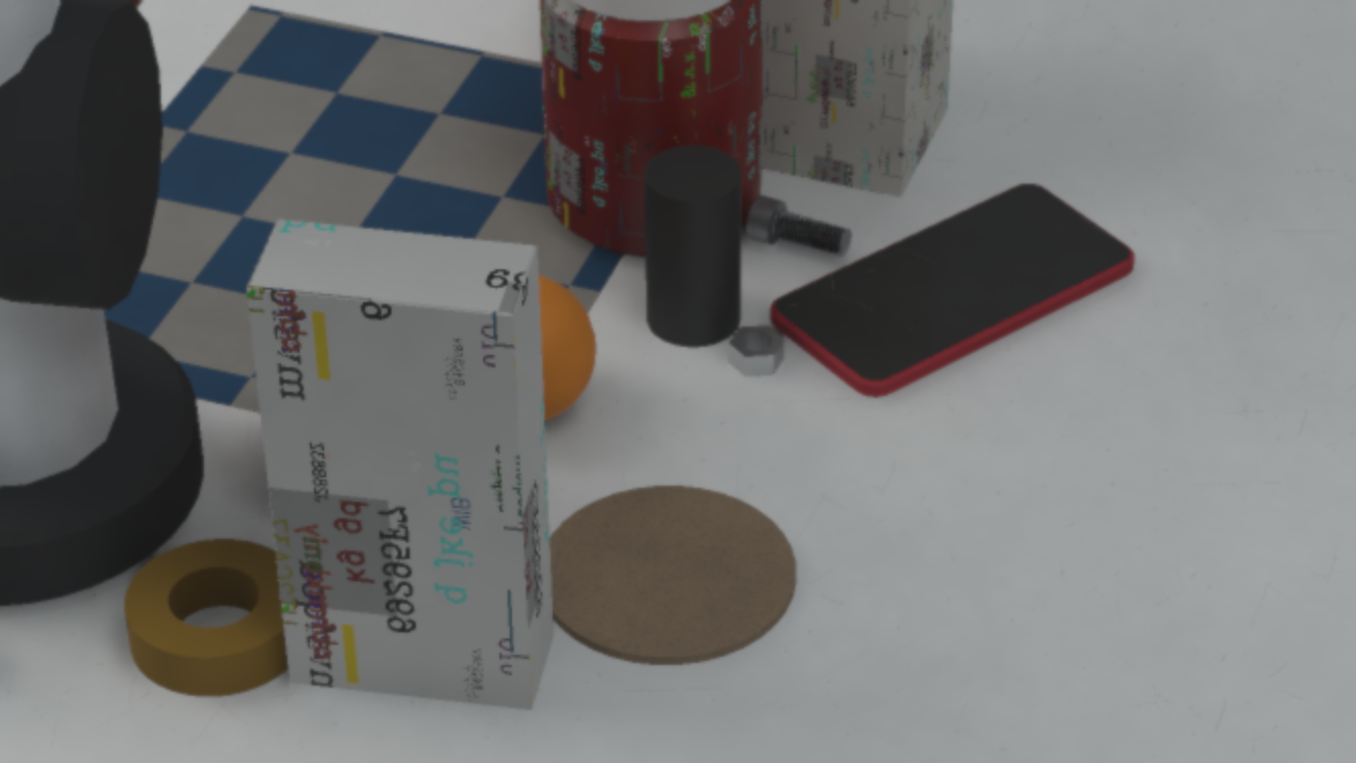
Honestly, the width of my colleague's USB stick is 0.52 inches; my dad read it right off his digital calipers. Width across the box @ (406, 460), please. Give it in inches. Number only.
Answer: 3.7
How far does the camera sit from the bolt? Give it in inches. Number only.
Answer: 55.4
